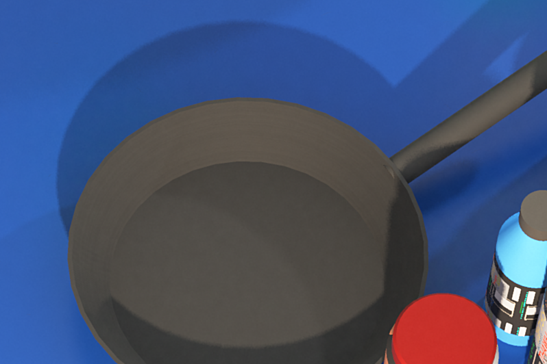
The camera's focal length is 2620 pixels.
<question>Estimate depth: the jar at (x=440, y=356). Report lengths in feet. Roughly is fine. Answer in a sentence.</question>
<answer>The range from the camera to the jar at (x=440, y=356) is 5 ft.</answer>
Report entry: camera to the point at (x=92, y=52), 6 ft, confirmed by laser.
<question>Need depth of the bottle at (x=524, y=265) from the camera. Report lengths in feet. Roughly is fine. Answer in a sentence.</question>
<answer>The distance between the lens and the bottle at (x=524, y=265) is 5 ft.</answer>
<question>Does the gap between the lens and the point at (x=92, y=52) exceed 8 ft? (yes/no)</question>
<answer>No</answer>
